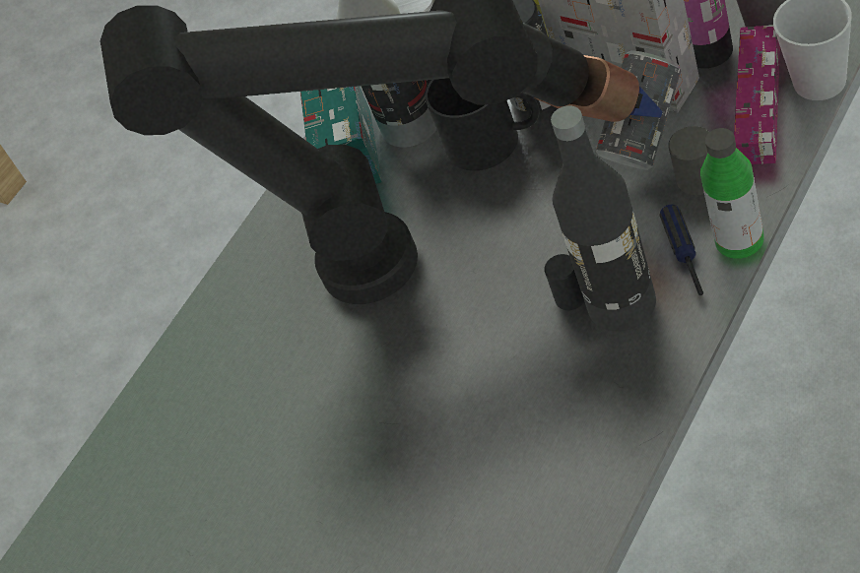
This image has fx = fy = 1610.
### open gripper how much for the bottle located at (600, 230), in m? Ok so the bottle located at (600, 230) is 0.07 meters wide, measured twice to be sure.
0.07 meters

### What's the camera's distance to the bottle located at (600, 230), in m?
around 1.54 meters

